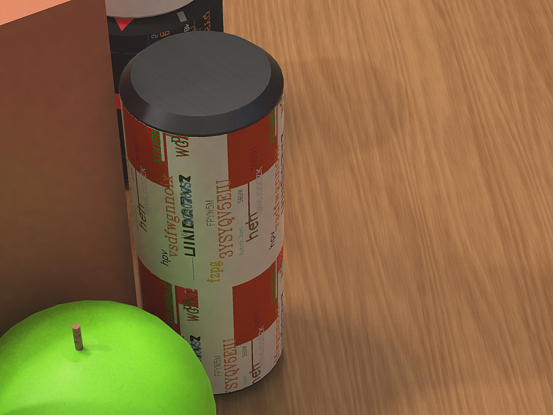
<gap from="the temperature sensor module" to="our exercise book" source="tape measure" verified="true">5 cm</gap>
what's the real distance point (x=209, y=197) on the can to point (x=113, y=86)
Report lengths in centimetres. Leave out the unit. 4.7
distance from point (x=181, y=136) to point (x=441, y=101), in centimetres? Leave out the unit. 24.5
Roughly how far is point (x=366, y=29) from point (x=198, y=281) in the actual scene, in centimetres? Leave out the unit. 25.7
